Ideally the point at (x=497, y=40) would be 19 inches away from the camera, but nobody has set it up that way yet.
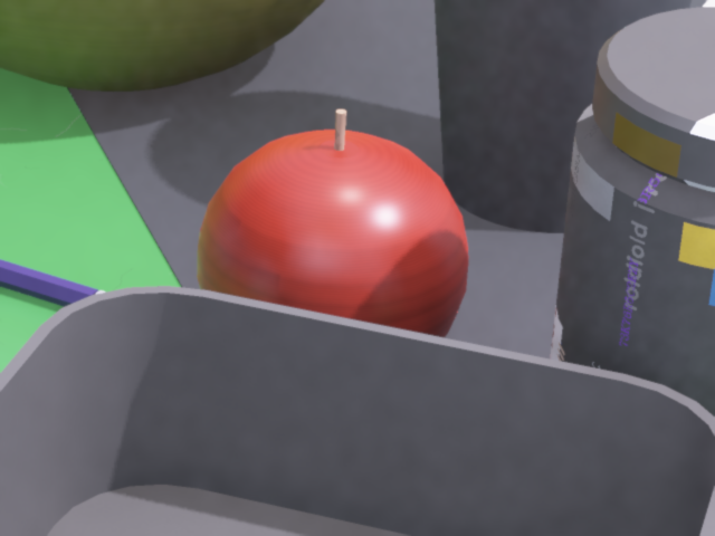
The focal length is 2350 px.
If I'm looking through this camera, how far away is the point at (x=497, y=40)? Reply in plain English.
Its depth is about 25.6 inches.
